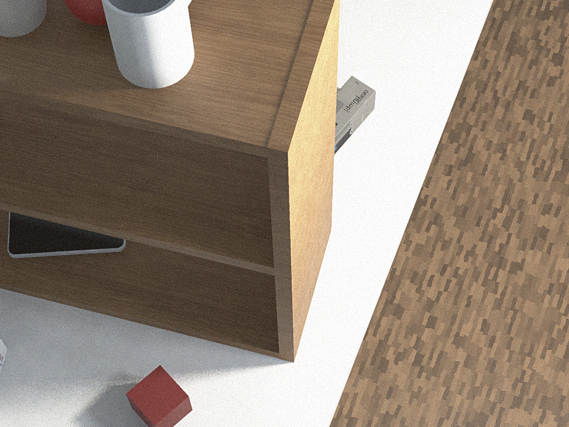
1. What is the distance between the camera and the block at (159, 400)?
1375 mm.
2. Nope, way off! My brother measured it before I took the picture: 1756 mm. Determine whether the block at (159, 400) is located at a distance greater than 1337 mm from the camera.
Yes.
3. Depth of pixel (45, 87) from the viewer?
1323 mm.
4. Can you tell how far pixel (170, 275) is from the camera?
1888 mm.
